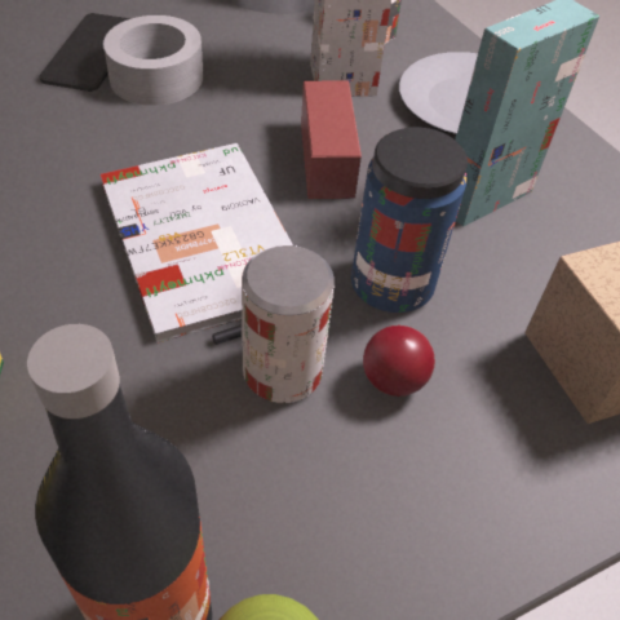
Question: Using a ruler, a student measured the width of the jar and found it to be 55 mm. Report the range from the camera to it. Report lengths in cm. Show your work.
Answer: True size = 5.5 cm (your figure)
Edge pixels: (361, 208), (452, 231)
Size in the image = √((452 − 361)² + (231 − 208)²) = 94 px
Focal length ≈ 740 px
Distance from the camera = focal length × true size ÷ size in the image = 740 × 5.5 ÷ 94 = 43.3 cm
